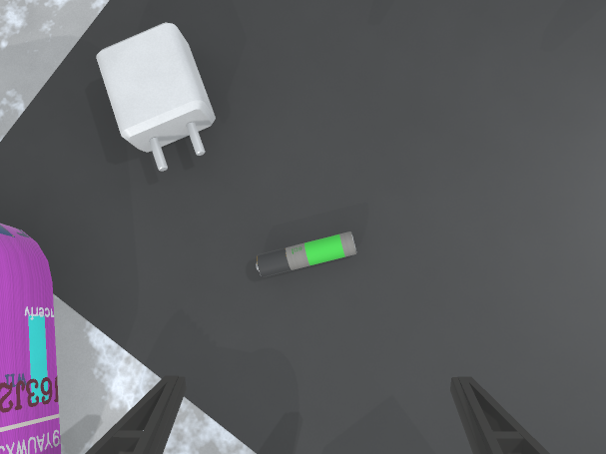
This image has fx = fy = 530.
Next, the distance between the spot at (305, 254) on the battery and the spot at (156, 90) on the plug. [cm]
~10.1 cm
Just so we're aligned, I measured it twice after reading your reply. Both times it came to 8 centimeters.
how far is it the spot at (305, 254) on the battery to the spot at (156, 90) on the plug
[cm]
8 cm
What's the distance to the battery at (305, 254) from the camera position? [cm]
~18.4 cm
